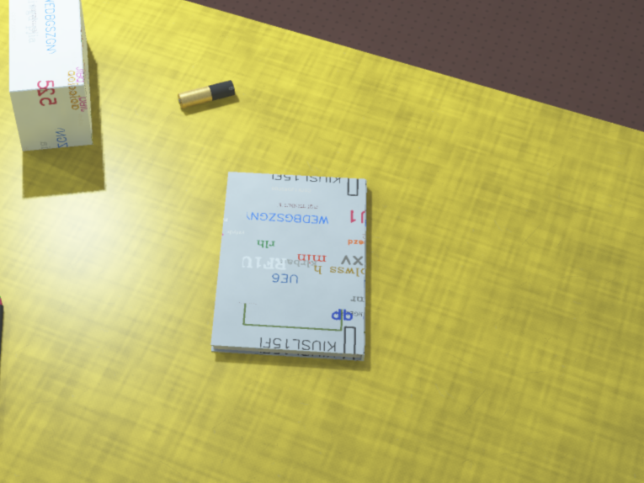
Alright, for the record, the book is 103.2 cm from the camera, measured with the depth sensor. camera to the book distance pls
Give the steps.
Depth = 103.2 cm (as stated)
No estimate is needed, so the answer is 103.2 cm.
